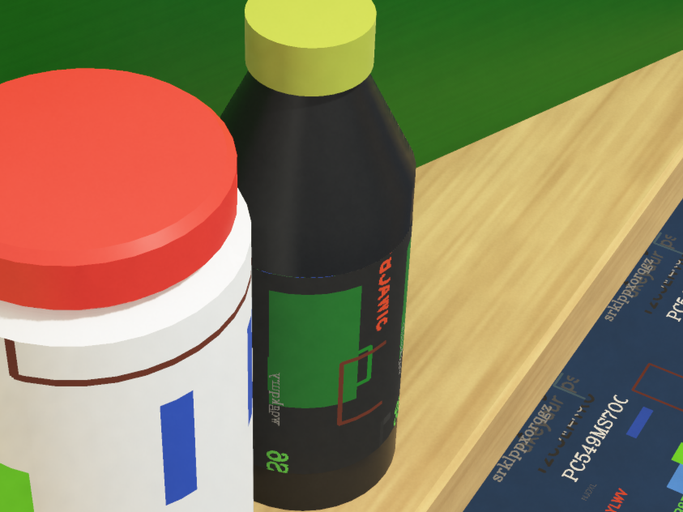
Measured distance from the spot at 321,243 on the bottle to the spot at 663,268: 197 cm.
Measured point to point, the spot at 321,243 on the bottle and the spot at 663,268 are 197 cm apart.
